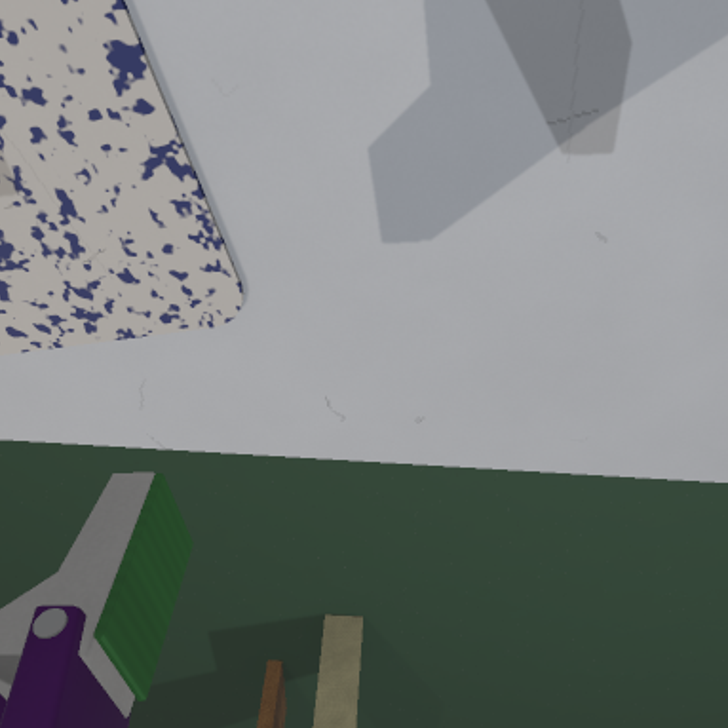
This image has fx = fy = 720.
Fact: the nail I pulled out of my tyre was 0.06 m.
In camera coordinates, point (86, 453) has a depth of 1.661 m.
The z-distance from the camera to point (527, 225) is 0.148 m.
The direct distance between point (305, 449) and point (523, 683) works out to 2.471 m.
